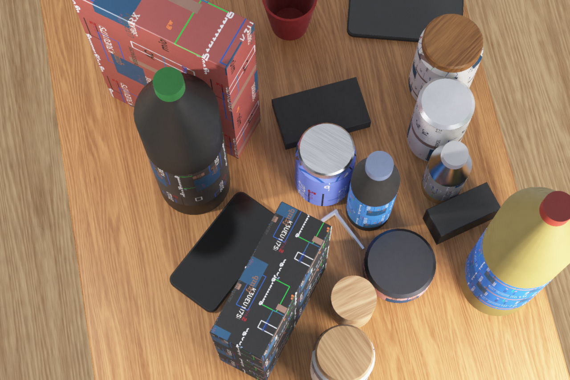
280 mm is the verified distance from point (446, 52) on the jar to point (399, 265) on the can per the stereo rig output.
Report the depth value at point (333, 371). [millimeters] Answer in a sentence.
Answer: The z-distance from the camera to point (333, 371) is 1235 mm.
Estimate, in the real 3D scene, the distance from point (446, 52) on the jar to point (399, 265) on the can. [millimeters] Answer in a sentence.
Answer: Measured point to point, point (446, 52) on the jar and point (399, 265) on the can are 280 mm apart.
